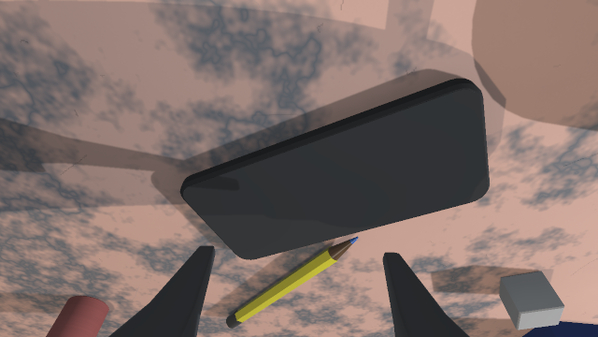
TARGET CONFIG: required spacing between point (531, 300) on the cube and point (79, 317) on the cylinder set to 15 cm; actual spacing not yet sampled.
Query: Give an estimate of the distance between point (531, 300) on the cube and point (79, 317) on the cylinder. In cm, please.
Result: 32.1 cm
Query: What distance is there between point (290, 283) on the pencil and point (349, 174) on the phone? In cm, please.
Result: 10.3 cm
